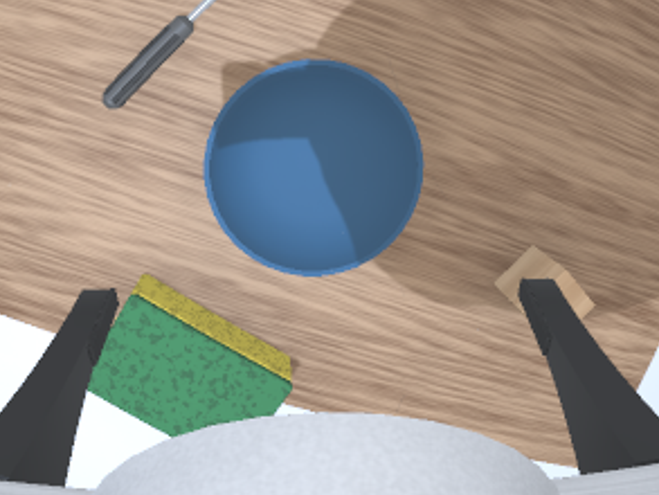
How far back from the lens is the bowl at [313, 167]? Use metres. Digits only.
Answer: 0.354
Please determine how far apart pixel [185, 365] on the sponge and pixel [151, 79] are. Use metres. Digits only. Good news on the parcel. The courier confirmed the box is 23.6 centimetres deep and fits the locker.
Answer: 0.156
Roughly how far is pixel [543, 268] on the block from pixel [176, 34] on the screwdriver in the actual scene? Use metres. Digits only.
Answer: 0.237
